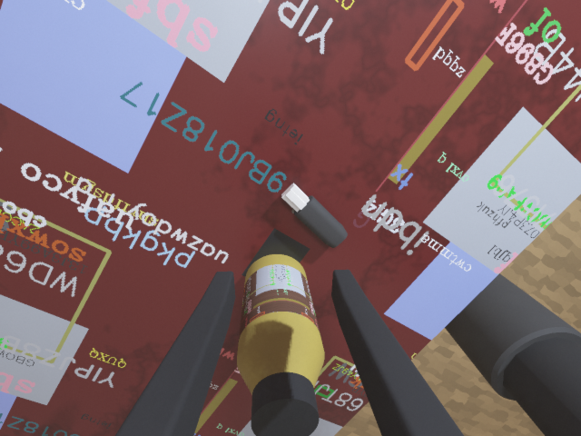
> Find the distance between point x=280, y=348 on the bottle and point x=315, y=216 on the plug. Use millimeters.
Roughly 87 millimetres.
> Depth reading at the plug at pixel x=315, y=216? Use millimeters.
Roughly 197 millimetres.
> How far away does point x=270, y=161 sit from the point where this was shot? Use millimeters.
Roughly 194 millimetres.
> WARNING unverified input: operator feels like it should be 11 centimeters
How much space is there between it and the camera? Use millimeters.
Roughly 194 millimetres.
